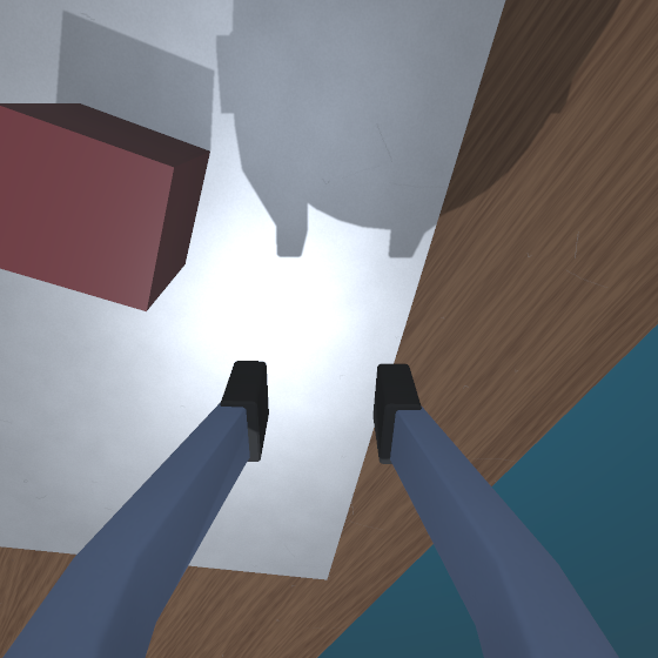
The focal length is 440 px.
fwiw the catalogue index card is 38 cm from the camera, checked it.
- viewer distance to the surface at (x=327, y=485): 22.9 cm
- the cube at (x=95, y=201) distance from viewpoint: 11.8 cm
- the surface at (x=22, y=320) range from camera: 18.2 cm
